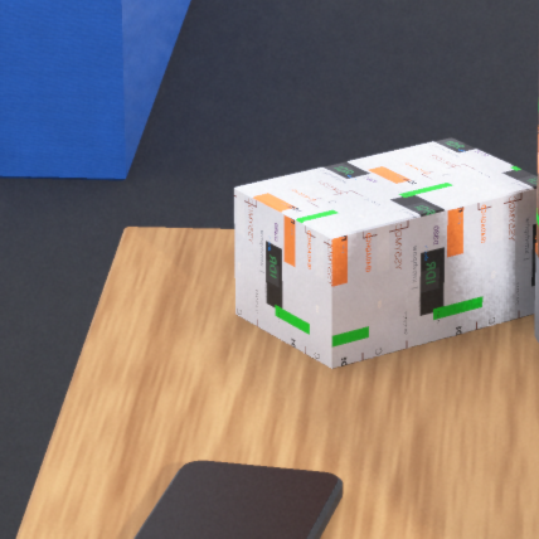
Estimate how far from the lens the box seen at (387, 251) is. Around 1.48 metres
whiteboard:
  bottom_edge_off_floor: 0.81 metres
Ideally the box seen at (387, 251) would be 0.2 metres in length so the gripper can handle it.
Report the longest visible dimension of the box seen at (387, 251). Around 0.14 metres
